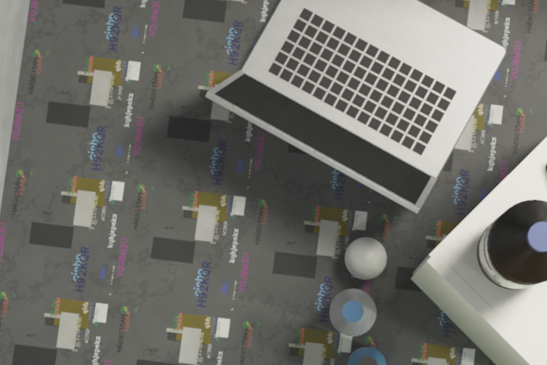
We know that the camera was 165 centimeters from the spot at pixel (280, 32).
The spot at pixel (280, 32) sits 165 centimeters from the camera.
